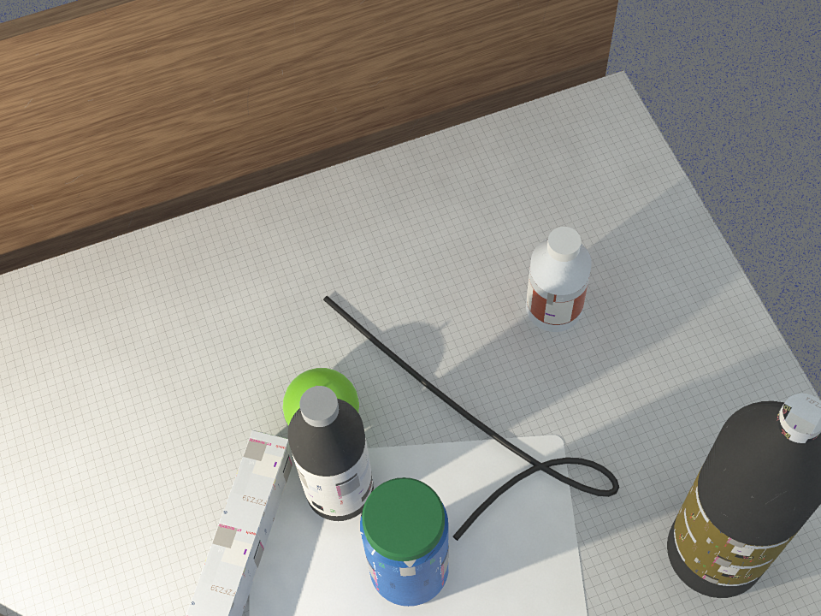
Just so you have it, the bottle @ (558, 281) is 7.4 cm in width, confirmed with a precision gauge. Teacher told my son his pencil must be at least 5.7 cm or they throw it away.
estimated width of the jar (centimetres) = 9.4
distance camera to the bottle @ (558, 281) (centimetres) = 151.5
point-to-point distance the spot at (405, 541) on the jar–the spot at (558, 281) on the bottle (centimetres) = 41.3
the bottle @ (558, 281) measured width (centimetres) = 7.4
